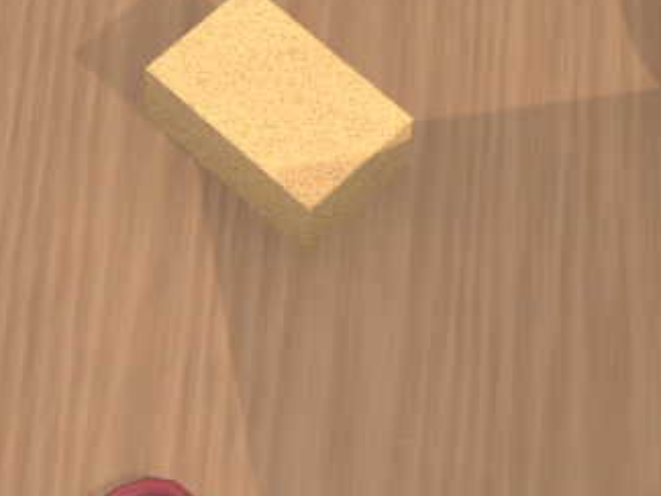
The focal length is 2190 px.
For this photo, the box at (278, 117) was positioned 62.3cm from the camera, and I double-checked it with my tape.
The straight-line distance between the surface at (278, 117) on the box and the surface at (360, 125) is 2.3cm.
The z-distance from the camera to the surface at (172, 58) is 63cm.
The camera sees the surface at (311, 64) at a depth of 63.2cm.
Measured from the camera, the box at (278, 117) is 62.3cm away.
